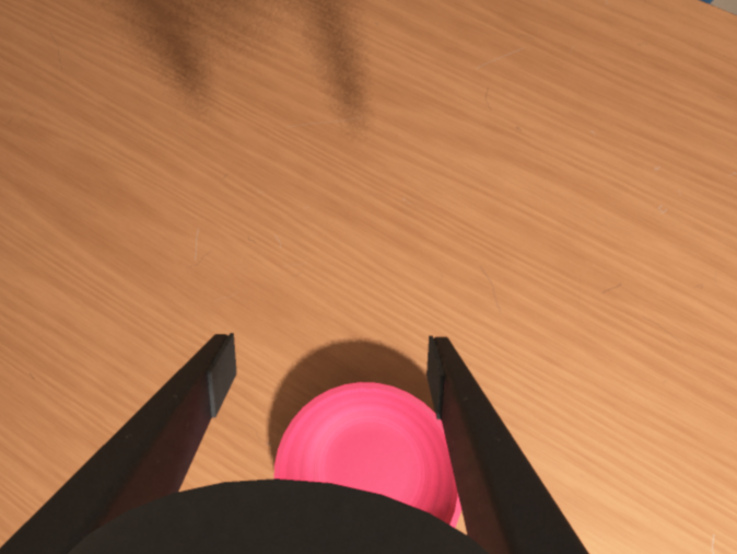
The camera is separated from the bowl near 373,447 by 27.6 centimetres.
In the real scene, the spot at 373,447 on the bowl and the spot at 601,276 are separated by 15.8 centimetres, point to point.
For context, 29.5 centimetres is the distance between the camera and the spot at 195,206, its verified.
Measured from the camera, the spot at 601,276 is 26 centimetres away.
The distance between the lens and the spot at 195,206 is 29.5 centimetres.
